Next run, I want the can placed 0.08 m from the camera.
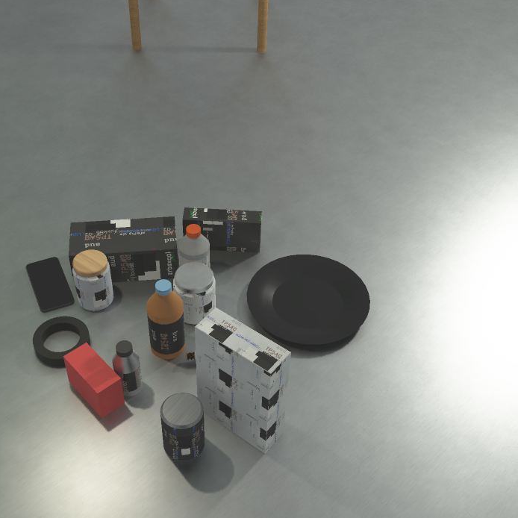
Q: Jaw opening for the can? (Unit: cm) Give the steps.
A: Depth ~ 133.7 cm
Opposite edges: (162, 427), (203, 426)
Size in the image = sqrt((203 - 162)**2 + (427 - 426)**2) = 41 px
Focal length ~ 790 px
Real size = depth * size in the image / focal length = 133.7 * 41 / 790 = 6.9 cm
